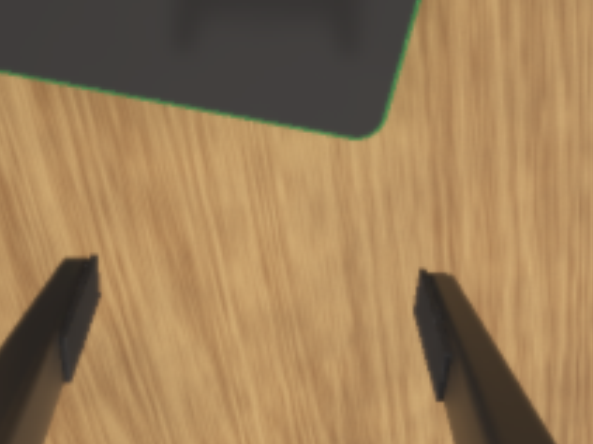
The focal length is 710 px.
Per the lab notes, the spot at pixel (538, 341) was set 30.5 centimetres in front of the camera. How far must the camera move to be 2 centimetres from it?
28.5 centimetres
